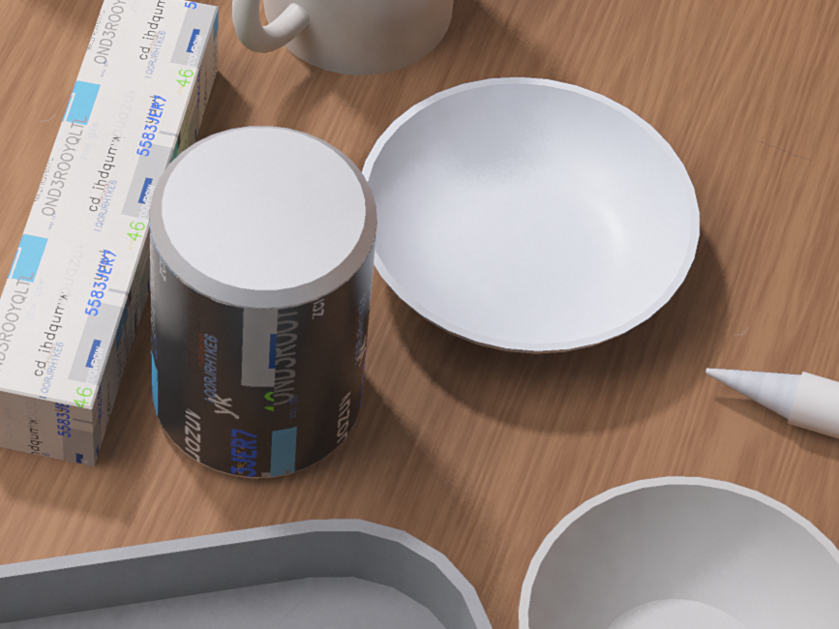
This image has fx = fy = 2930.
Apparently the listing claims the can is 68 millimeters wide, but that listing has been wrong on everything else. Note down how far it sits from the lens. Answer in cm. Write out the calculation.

True span: about 7.2 cm
Endpoints: (151, 301), (370, 301)
Span in pixels = 370 - 151 = 219 px
Depth = focal length * true span / span in pixels = 2930 * 7.2 / 219 = 96.3 cm
